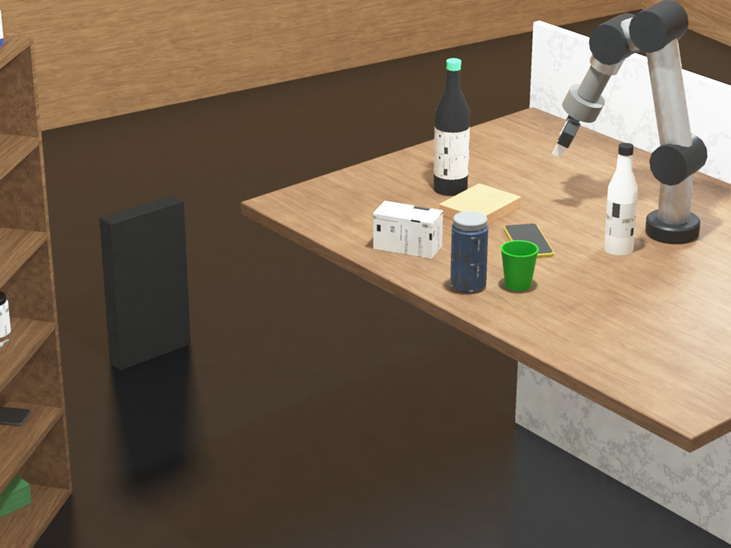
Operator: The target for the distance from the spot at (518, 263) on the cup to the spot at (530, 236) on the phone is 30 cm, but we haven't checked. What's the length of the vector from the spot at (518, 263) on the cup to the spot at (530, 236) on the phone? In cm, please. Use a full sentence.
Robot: Going straight from the spot at (518, 263) on the cup to the spot at (530, 236) on the phone covers 25 cm.
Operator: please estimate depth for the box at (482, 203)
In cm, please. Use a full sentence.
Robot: In camera coordinates, the box at (482, 203) has a depth of 378 cm.
